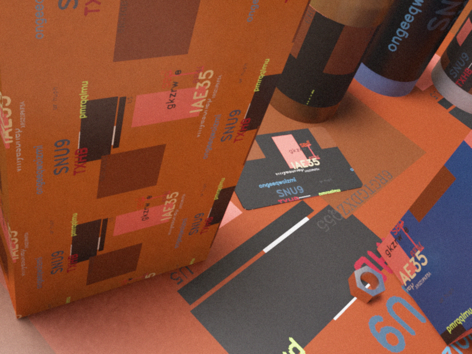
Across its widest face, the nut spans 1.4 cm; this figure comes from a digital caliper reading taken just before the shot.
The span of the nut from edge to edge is 1.4 cm.
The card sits 27 cm from the camera.
